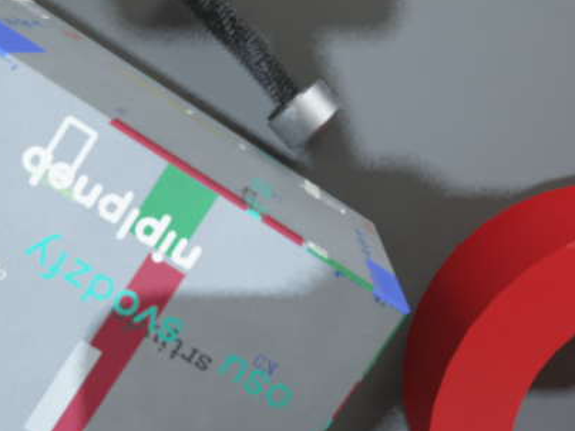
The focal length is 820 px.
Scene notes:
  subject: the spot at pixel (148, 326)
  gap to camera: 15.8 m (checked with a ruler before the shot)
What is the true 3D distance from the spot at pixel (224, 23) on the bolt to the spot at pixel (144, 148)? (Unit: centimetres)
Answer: 7.2 centimetres
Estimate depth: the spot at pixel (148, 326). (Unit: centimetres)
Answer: About 15.8 centimetres, going by the photo. Is 15.8 m a typo?
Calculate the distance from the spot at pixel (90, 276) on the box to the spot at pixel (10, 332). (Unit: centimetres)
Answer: 1.9 centimetres
